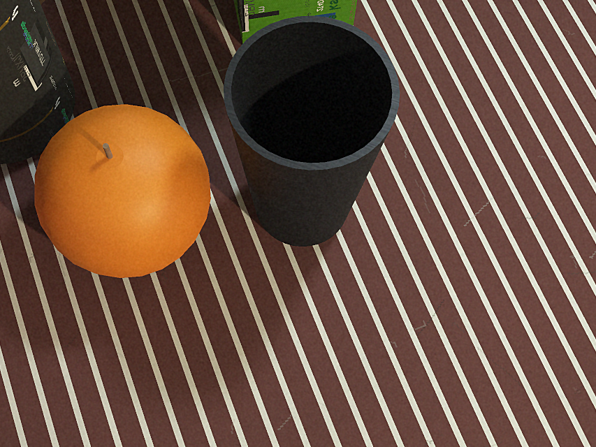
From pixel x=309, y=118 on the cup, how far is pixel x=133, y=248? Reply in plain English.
A string stretched from pixel x=309, y=118 on the cup to pixel x=133, y=248 would measure 10.5cm.
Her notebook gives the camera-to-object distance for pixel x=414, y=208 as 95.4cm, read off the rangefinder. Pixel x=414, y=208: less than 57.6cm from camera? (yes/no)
no
